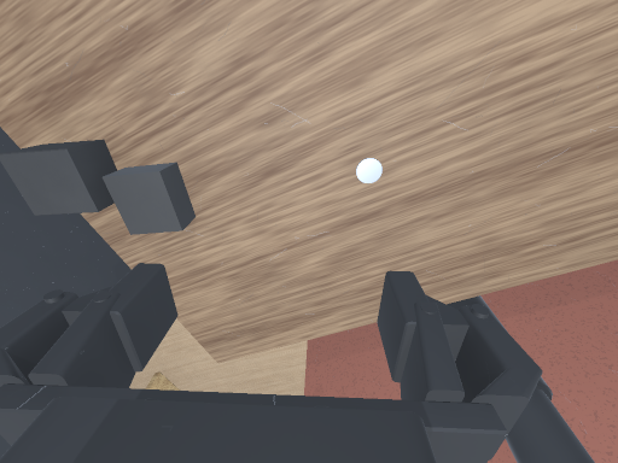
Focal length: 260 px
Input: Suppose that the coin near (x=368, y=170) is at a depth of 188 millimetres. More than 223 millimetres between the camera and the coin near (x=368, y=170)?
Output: No
